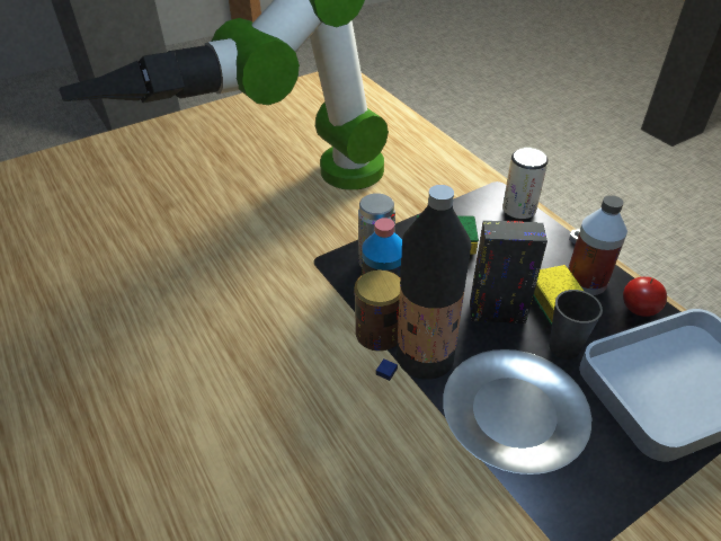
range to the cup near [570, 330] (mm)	888
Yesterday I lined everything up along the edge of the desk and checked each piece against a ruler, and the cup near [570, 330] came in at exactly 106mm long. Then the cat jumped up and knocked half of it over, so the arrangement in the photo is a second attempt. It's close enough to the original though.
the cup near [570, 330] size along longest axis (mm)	106
